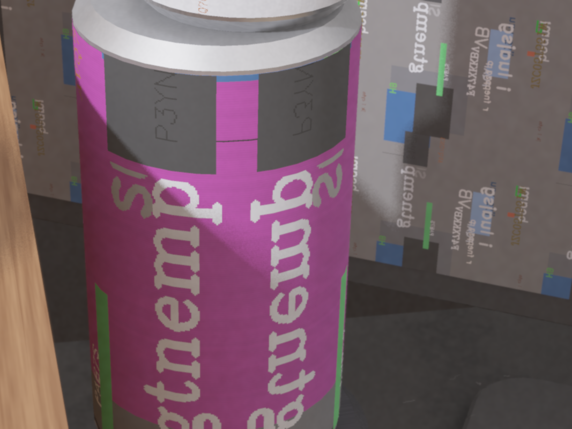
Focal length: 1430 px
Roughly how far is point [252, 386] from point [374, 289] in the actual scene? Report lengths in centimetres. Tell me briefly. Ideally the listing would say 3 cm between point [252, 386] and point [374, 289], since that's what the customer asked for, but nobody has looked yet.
About 54.7cm apart.
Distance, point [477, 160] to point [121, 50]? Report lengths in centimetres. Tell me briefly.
Just about 20.8cm.
